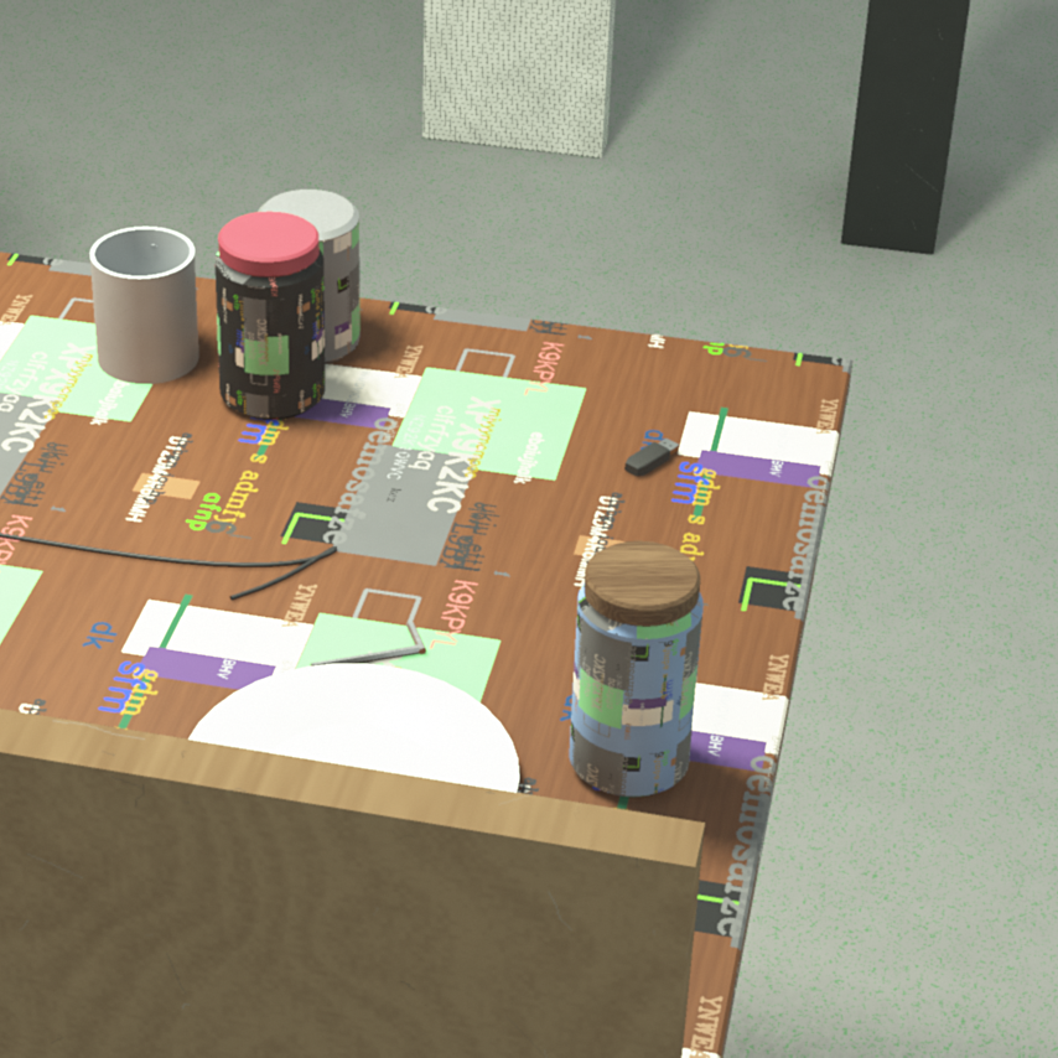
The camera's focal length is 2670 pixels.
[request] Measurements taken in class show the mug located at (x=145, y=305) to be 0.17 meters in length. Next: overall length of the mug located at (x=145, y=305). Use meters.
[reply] 0.17 meters.
